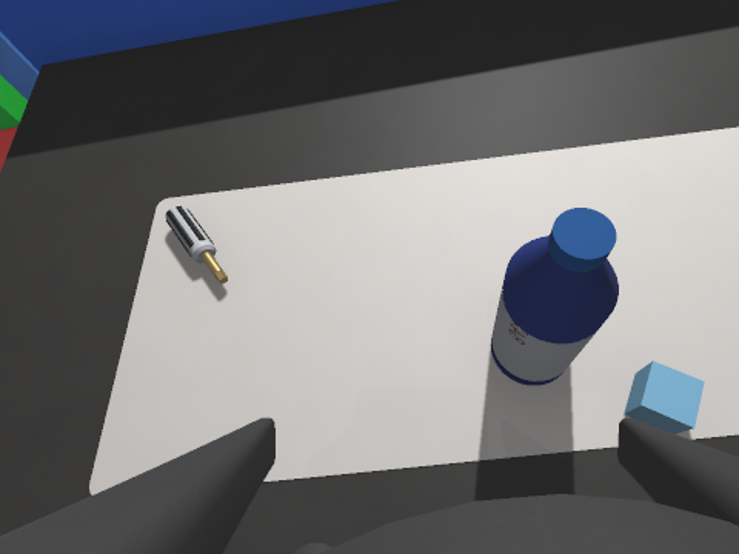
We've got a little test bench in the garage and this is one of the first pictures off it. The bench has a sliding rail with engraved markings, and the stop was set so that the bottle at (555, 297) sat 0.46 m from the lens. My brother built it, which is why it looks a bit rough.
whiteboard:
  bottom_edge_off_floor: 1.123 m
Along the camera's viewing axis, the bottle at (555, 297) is 0.46 m out.
